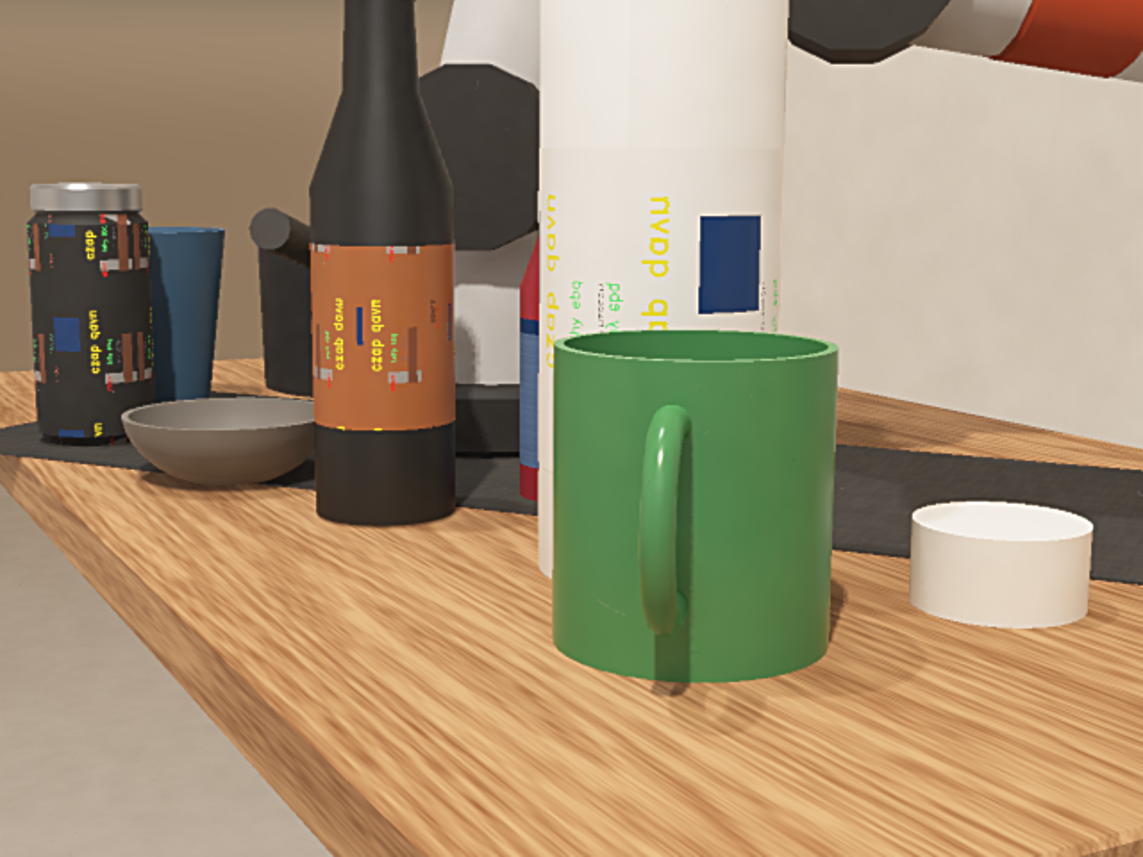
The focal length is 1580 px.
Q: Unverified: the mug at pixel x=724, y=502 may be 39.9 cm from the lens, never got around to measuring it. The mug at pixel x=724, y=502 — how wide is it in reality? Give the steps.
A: Depth ≈ 47.9 cm
Edges: (552, 504), (832, 508)
Span in the image = √((832 - 552)² + (508 - 504)²) = 280 px
True span = depth × span in the image / focal length = 47.9 × 280 / 1580 = 8.5 cm
